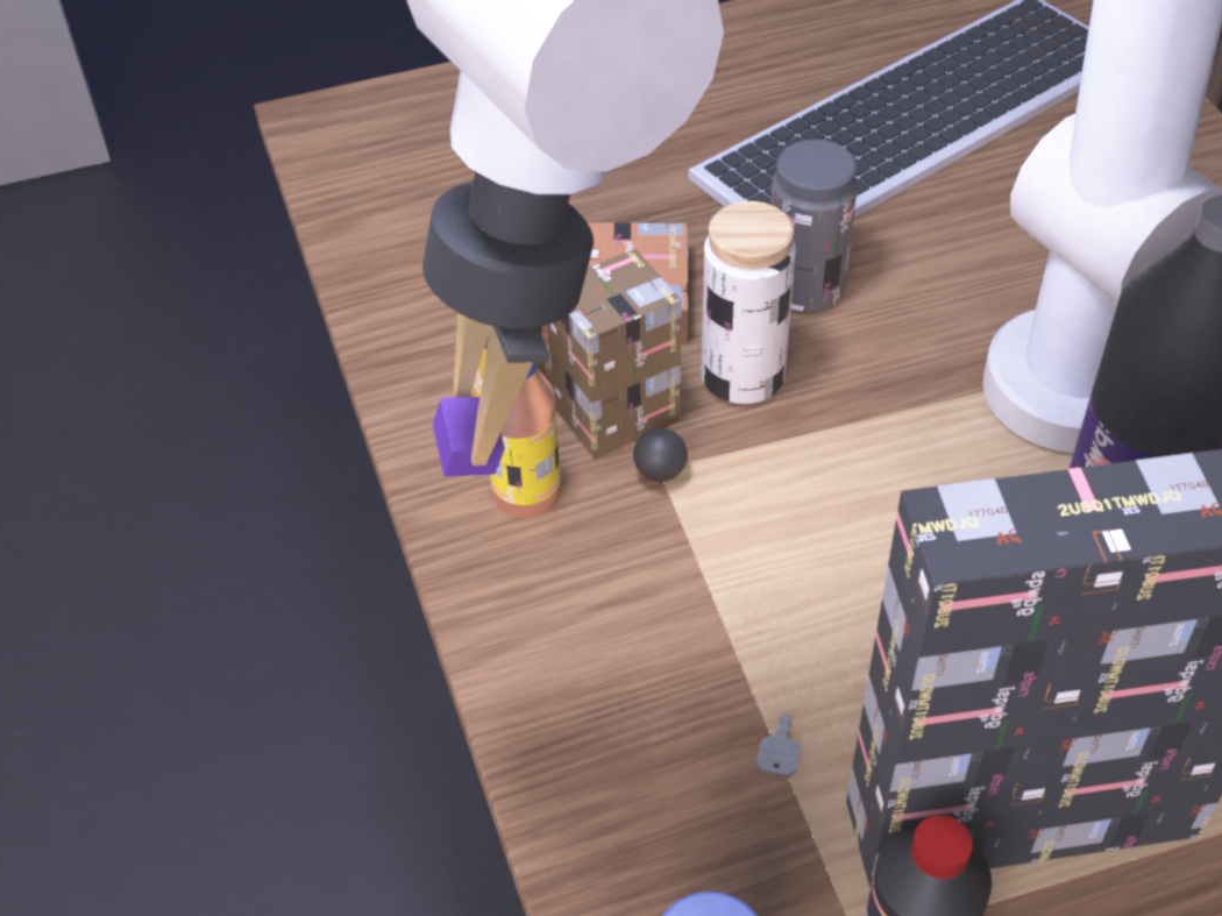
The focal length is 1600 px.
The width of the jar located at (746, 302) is 0.063 m.
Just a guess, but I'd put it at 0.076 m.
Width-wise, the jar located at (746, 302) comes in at 0.063 m.
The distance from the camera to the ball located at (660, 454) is 1.142 m.
